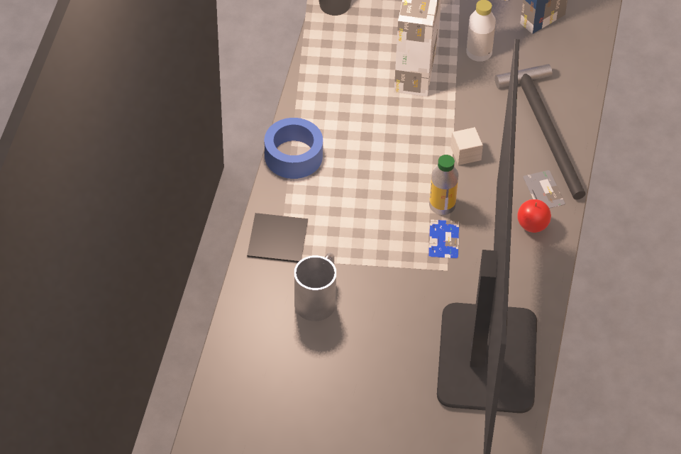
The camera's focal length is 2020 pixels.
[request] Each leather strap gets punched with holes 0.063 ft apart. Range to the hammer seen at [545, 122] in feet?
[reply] 12.7 ft
